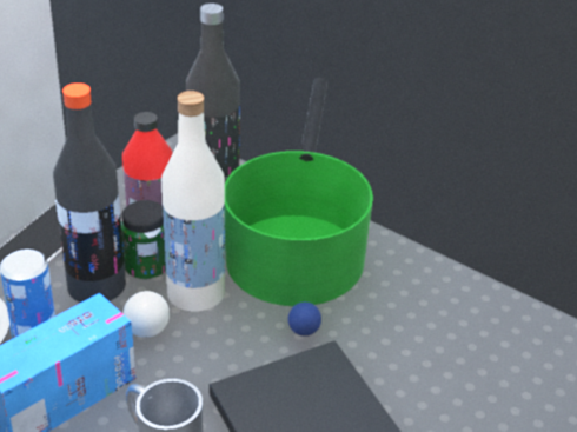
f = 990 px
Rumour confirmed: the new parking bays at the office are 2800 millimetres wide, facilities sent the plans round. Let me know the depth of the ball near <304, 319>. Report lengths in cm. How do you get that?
Actual size ≈ 4.0 cm
Edge pixels: (289, 319), (320, 319)
Size in the image = 320 - 289 = 31 px
Distance from the camera = focal length * actual size / size in the image = 990 * 4.0 / 31 = 127.7 cm
